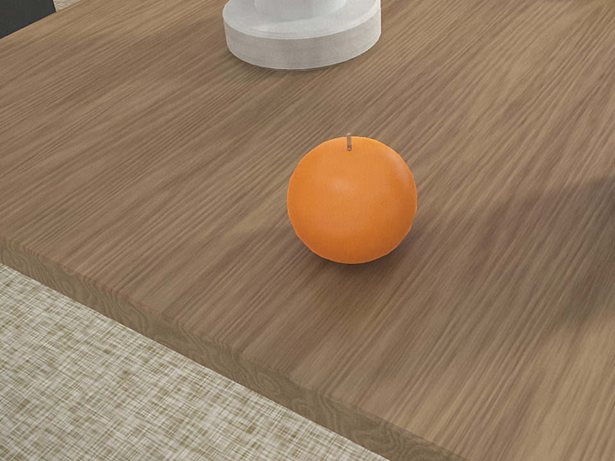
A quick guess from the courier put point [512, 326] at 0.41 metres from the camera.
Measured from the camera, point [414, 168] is 0.512 metres away.
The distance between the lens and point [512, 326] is 0.393 metres.
